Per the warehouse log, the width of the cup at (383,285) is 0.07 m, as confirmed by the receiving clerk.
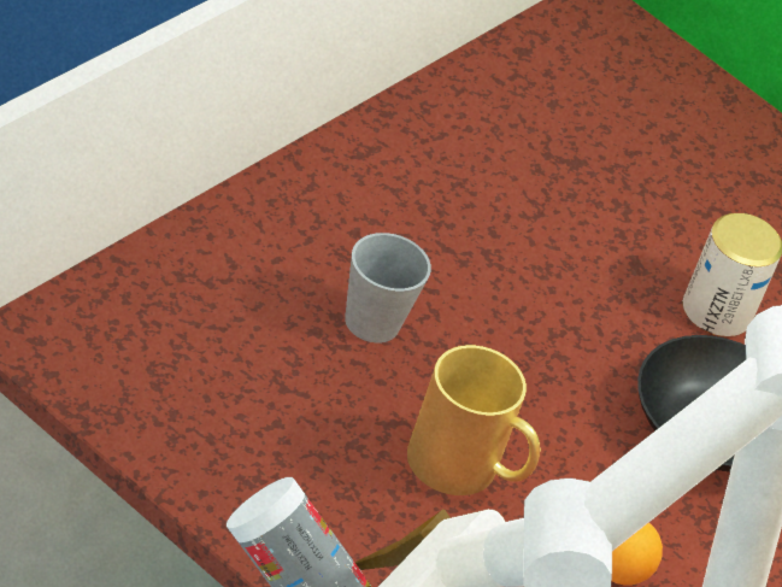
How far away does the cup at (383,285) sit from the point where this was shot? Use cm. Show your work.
True size = 7.0 cm (as stated)
Edge pixels: (348, 284), (420, 292)
Size in the image = sqrt((420 - 348)^2 + (292 - 284)^2) = 72 px
Focal length: about 3100 px
Distance = focal length * true size / size in the image = 3100 * 7.0 / 72 = 301.4 cm
